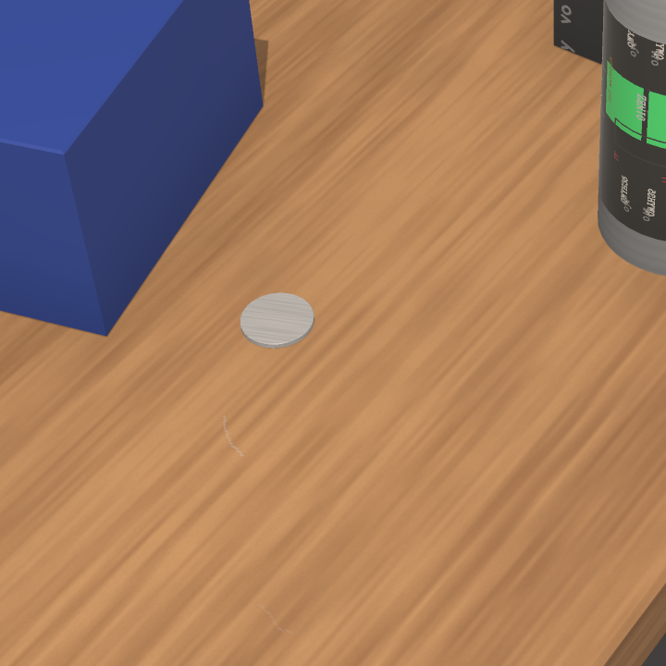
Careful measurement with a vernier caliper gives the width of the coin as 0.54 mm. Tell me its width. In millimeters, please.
It looks closer to 24 mm, so I'd double-check that 0.54 mm.
